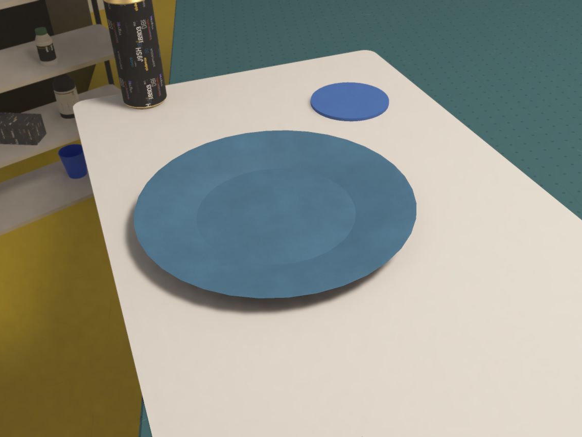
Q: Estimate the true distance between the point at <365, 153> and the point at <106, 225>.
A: 26.5 centimeters.
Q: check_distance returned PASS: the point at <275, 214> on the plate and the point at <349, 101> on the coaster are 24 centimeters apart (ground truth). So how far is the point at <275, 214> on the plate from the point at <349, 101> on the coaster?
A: 24 centimeters.
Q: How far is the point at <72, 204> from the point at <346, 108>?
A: 151.5 centimeters.
